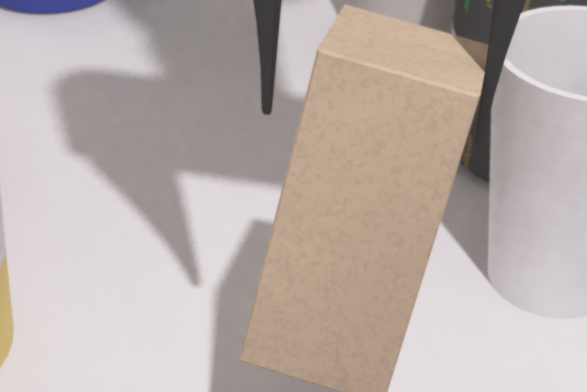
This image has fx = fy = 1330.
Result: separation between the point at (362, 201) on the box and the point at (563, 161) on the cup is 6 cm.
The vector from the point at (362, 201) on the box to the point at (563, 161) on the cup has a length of 6 cm.
